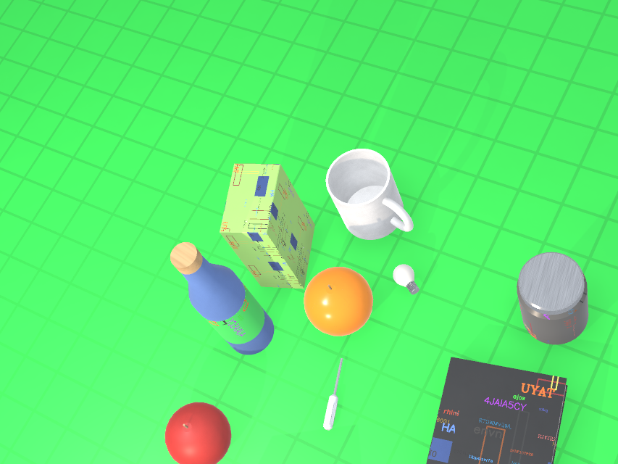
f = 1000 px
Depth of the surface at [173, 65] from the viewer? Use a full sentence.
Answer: The depth at the surface at [173, 65] is 147.3 cm.
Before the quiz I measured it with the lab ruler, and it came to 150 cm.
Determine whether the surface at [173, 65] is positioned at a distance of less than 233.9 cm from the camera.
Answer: Yep.
